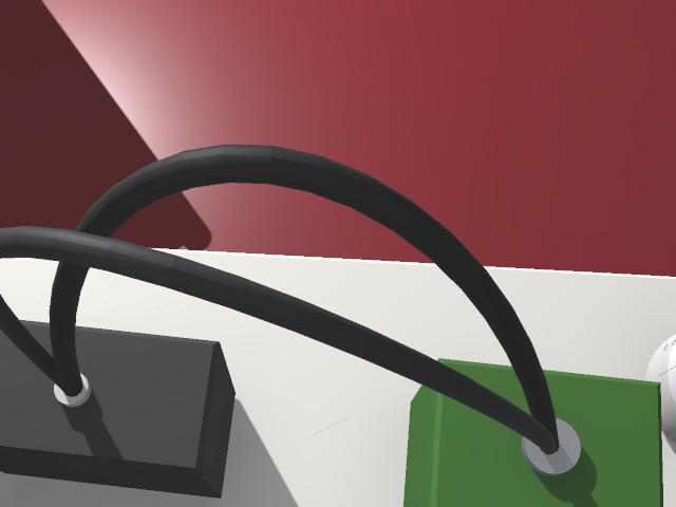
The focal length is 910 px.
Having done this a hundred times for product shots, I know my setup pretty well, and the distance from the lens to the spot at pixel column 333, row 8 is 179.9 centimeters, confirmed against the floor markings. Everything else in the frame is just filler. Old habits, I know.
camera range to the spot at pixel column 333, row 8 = 179.9 centimeters.
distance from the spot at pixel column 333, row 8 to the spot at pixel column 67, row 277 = 156.9 centimeters.
